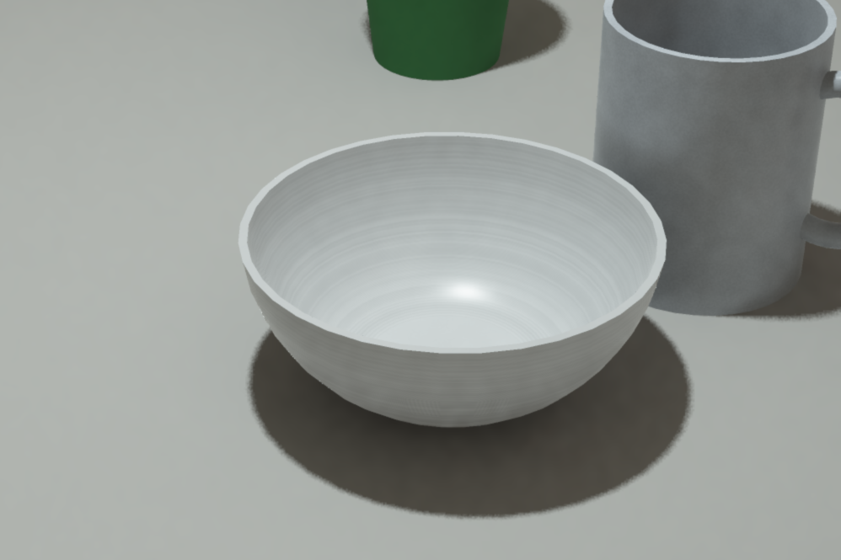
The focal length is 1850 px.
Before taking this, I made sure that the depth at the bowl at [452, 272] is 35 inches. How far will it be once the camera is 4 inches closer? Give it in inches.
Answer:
31
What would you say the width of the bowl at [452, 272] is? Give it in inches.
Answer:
6.8
